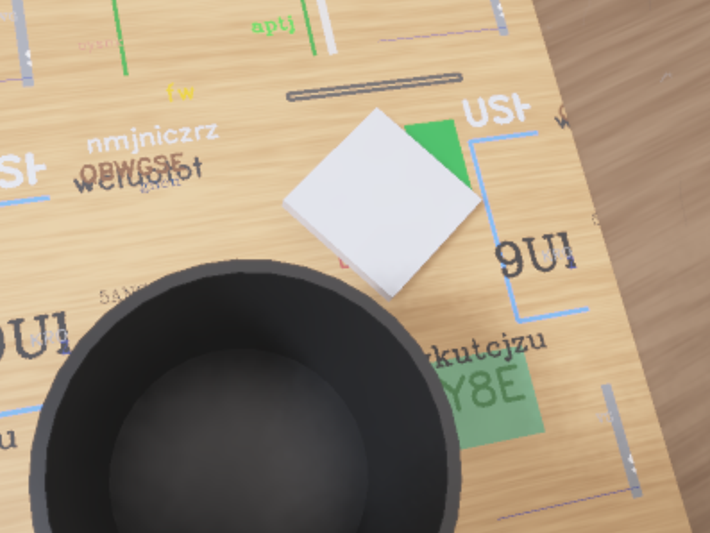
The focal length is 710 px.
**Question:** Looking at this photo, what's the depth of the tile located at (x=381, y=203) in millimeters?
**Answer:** 253 mm.

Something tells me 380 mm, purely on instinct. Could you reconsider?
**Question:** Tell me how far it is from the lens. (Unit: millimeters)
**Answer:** 253 mm.

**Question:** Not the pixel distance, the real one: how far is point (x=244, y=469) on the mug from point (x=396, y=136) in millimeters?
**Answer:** 129 mm.

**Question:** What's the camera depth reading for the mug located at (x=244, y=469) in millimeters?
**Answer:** 218 mm.

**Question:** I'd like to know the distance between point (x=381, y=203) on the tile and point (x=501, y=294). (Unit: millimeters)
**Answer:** 54 mm.

